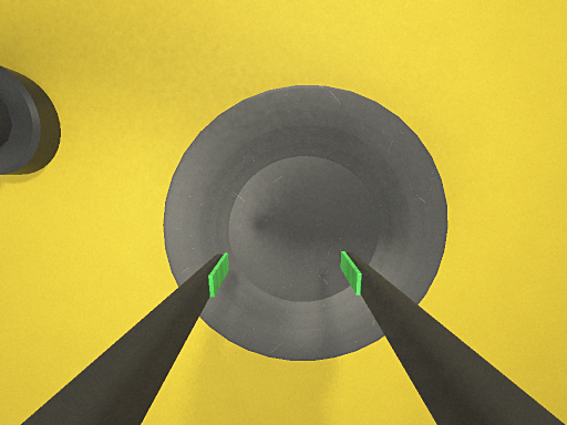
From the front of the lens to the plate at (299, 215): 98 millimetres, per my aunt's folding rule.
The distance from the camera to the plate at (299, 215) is 98 millimetres.
